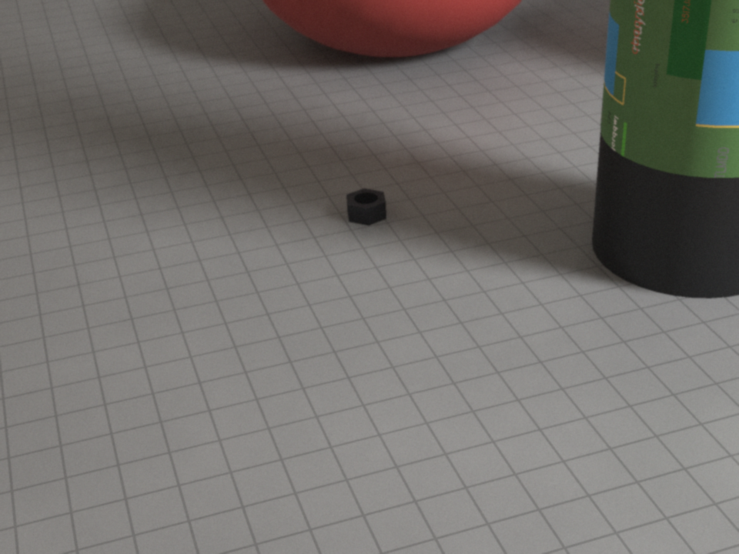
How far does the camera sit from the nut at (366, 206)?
37.2 cm from the camera.
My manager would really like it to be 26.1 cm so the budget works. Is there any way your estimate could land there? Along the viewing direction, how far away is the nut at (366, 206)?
About 37.2 cm.
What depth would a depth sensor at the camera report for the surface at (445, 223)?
37.4 cm.
